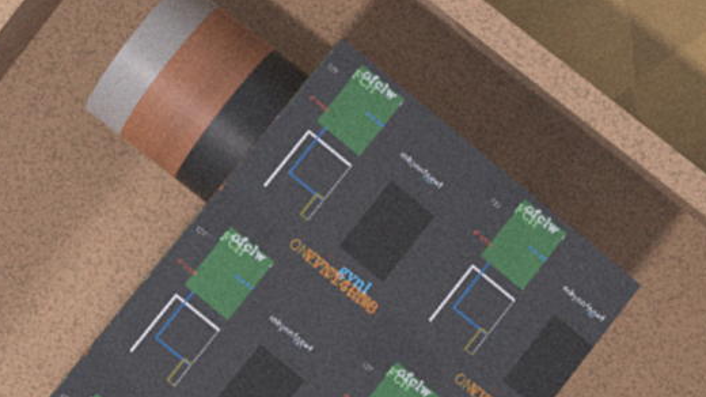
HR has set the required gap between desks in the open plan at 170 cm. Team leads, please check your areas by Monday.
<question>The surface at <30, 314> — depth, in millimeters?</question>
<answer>1164 mm</answer>
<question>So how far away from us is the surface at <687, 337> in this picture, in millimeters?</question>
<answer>1155 mm</answer>
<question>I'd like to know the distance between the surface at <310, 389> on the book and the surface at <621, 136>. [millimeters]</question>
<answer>136 mm</answer>
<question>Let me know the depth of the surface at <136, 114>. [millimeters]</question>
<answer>1113 mm</answer>
